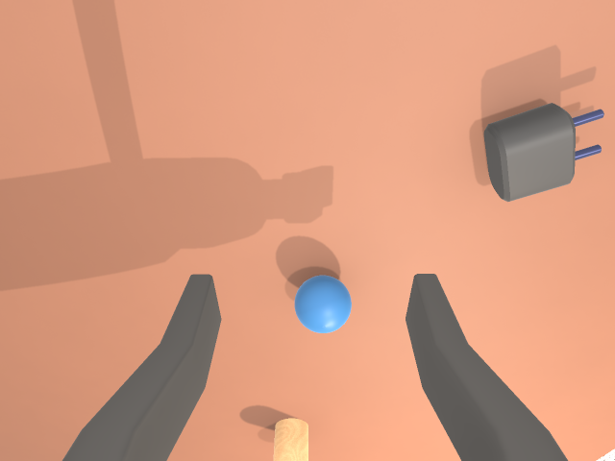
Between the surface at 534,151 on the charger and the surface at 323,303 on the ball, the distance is 0.135 meters.
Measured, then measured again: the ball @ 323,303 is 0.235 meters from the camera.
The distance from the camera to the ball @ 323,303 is 0.235 meters.
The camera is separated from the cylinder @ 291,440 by 0.362 meters.
